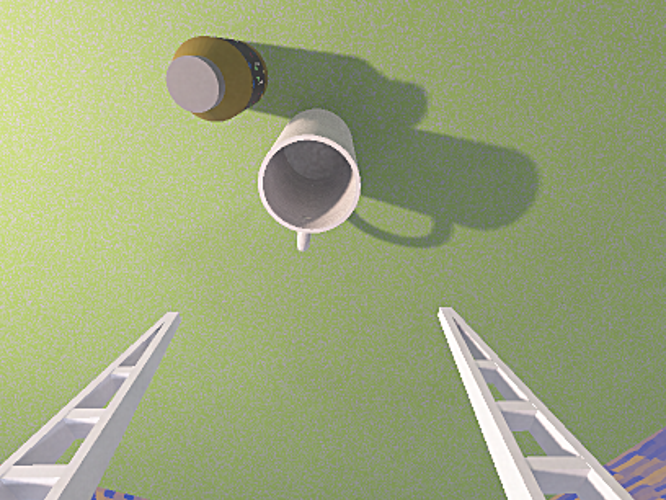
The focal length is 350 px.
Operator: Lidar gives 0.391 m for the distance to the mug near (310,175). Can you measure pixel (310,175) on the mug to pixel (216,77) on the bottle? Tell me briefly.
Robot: I get 0.17 m.
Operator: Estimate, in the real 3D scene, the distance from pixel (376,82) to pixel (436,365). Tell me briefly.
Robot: I get 0.421 m.
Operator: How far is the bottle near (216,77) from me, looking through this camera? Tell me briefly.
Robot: The camera is 0.233 m from the bottle near (216,77).
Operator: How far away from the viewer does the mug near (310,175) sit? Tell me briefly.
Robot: The camera is 0.391 m from the mug near (310,175).
